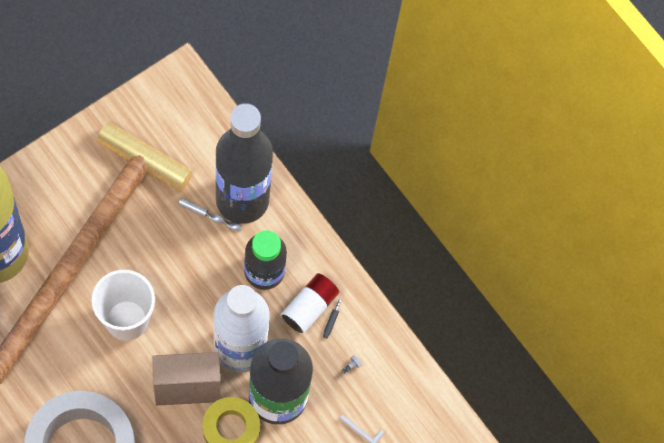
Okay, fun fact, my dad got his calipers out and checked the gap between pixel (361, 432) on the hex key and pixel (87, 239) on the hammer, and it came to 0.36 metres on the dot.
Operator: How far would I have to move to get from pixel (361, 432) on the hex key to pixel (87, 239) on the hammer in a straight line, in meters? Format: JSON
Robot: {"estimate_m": 0.36}
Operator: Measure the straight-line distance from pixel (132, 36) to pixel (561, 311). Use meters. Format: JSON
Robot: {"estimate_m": 0.88}
